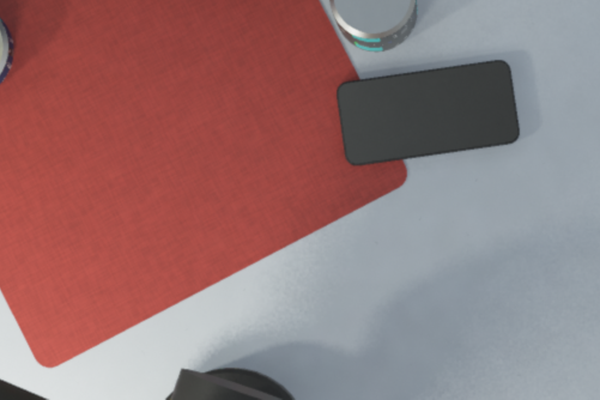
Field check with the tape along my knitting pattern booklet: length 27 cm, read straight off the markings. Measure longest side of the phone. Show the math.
Distance ≈ 211.9 cm
Opposite edges: (340, 125), (514, 100)
Span in the image = √((514 − 340)² + (125 − 100)²) = 176 px
Focal length ≈ 2380 px
Actual span = distance × span in the image / focal length = 211.9 × 176 / 2380 = 15.7 cm
